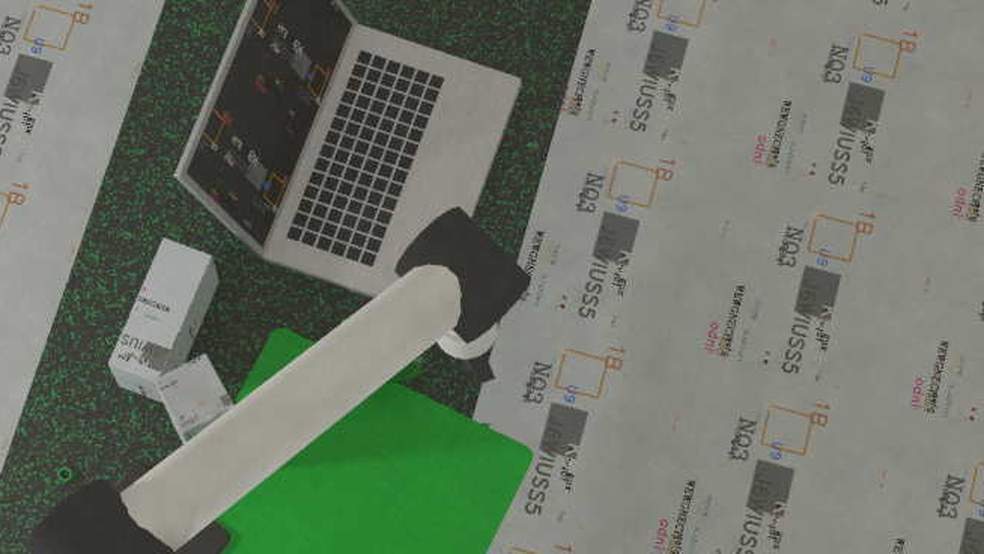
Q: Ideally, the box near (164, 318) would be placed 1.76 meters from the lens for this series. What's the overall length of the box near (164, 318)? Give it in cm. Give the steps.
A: Depth ≈ 207.3 cm
Edge pixels: (134, 391), (195, 250)
Apparent span = √((195 - 134)² + (391 - 250)²) = 154 px
Focal length ≈ 1780 px
Actual span = depth · apparent span / focal length = 207.3 · 154 / 1780 = 17.9 cm
